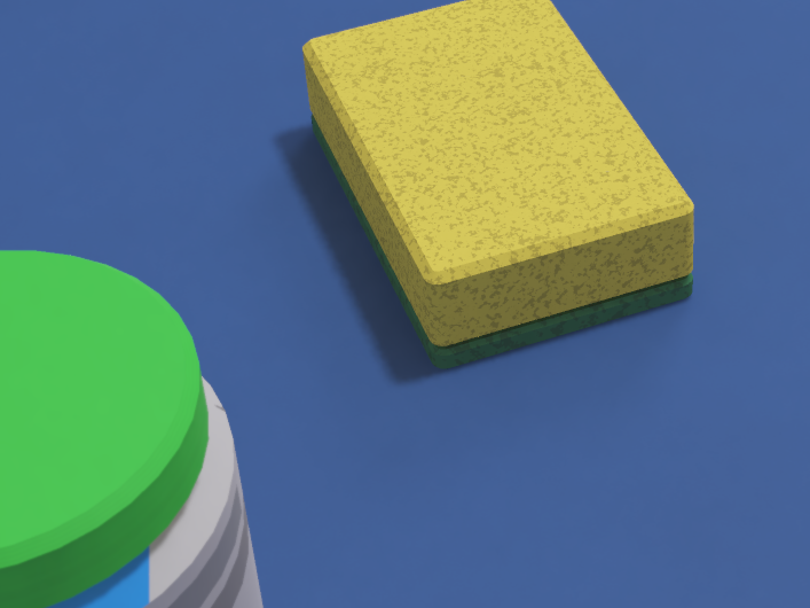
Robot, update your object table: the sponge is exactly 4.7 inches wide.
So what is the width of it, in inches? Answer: 4.7 inches wide.
